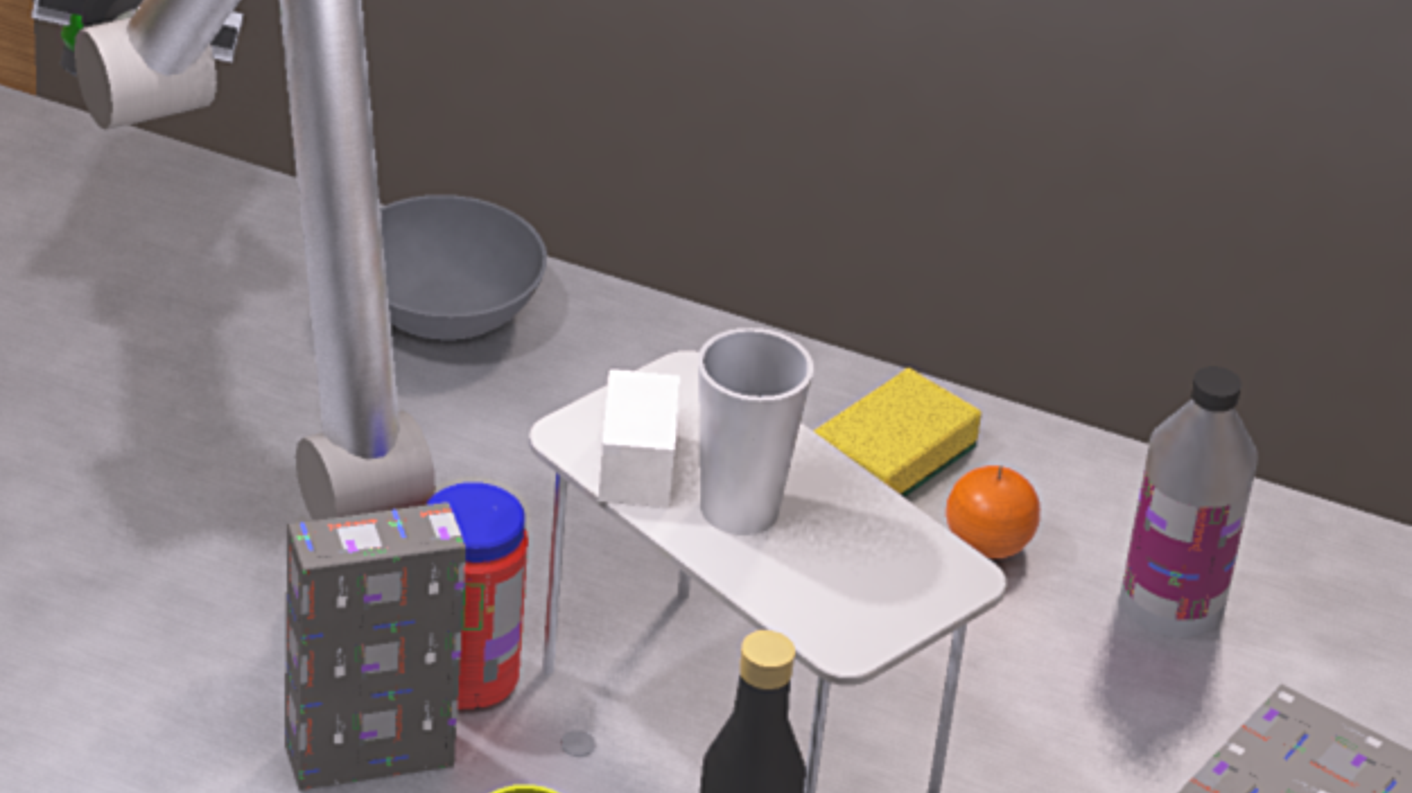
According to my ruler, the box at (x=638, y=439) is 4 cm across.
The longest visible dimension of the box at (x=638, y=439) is 7 cm.
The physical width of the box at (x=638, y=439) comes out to 4 cm.
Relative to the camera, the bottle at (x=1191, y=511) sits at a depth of 235 cm.
